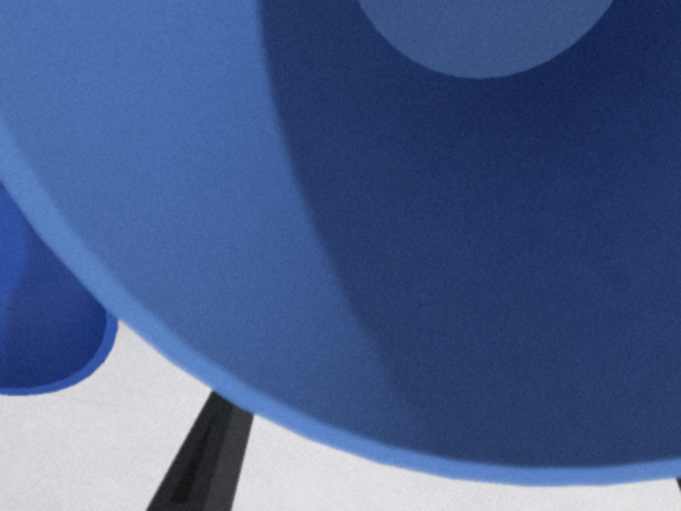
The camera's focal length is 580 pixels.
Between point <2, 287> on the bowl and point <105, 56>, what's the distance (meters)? Around 0.148 metres
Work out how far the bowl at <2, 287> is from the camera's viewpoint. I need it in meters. Around 0.178 metres
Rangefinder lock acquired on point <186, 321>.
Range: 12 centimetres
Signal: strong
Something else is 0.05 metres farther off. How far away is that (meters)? 0.17 metres
